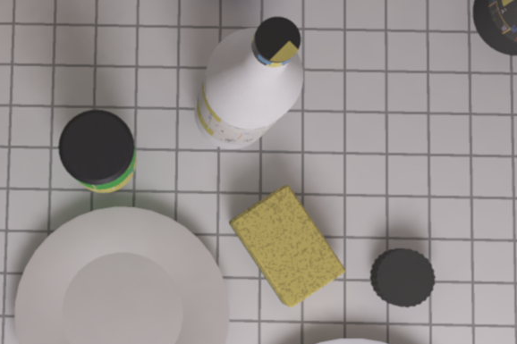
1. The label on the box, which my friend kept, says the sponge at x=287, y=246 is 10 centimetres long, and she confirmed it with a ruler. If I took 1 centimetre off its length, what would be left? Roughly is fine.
That comes to 9 centimetres.
